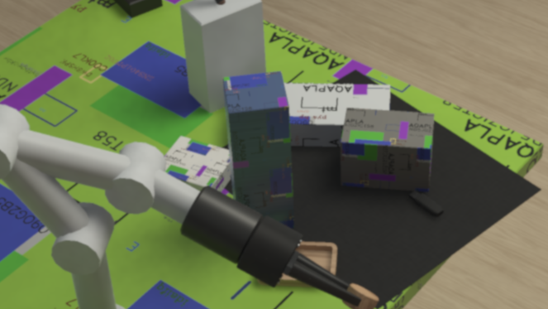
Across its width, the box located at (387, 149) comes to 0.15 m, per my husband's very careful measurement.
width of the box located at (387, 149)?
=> Based on your figure, 0.15 m.
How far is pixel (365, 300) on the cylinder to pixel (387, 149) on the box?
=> 0.4 m
